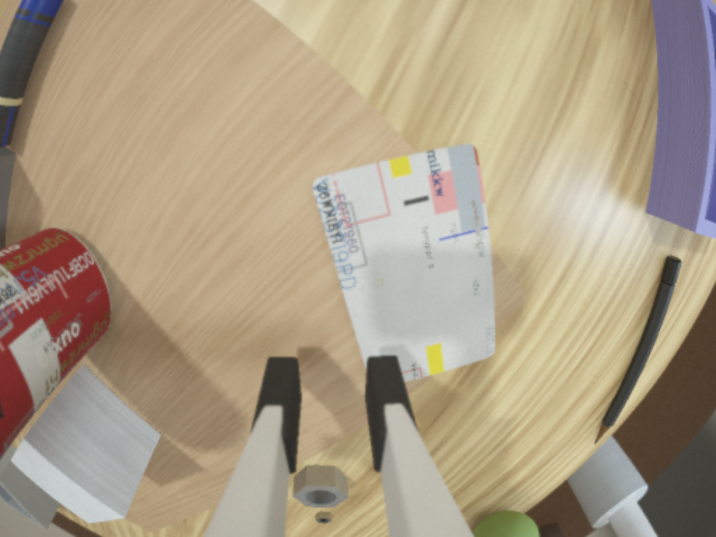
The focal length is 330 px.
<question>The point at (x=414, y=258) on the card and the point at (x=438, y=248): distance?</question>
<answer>Around 0.9cm.</answer>
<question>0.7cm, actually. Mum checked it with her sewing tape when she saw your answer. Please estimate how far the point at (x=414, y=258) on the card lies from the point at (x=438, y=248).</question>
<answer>Using the given value, 0.7cm.</answer>
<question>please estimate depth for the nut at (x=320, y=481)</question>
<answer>The camera is 11.1cm from the nut at (x=320, y=481).</answer>
